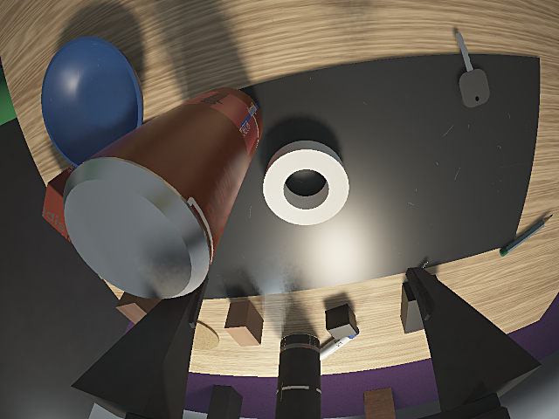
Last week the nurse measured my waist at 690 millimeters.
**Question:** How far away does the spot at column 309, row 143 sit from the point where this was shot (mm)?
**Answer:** 178

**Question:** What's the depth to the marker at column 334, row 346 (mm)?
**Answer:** 313

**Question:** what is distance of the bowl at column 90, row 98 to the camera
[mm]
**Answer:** 165

